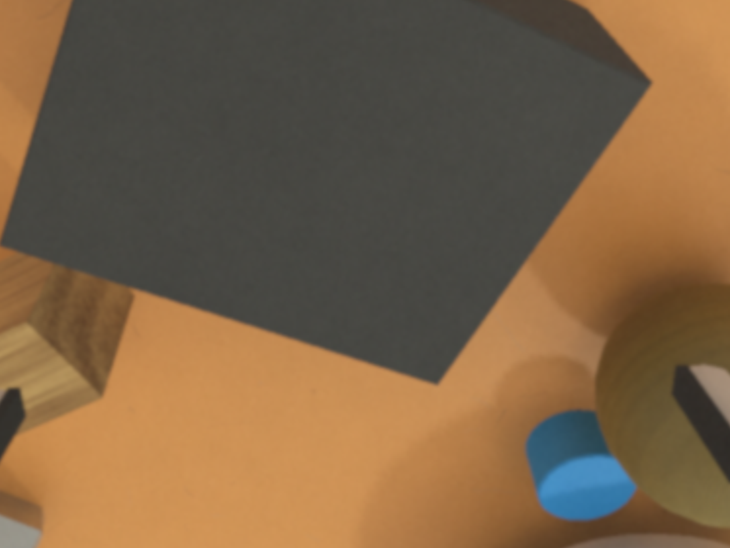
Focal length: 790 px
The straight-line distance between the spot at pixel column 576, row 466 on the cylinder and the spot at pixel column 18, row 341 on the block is 188 mm.
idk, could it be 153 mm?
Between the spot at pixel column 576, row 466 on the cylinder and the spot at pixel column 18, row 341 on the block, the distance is 188 mm.
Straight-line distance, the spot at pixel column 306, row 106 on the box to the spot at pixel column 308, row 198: 23 mm.
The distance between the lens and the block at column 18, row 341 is 208 mm.
